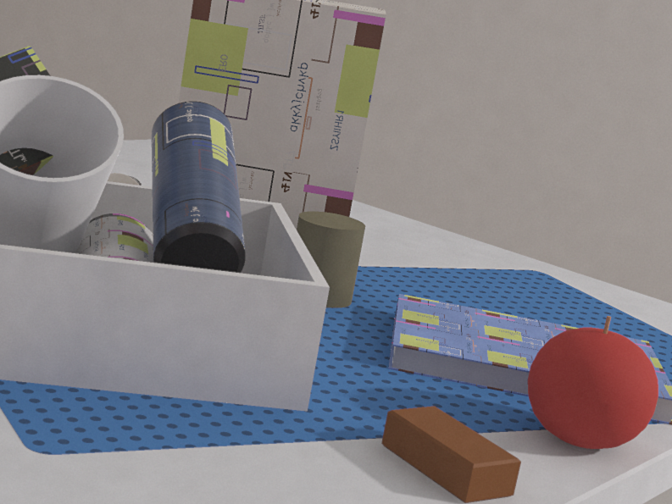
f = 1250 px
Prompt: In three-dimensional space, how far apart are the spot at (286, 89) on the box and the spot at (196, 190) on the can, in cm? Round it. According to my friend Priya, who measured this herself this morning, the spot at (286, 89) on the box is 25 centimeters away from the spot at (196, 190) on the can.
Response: 25 centimeters

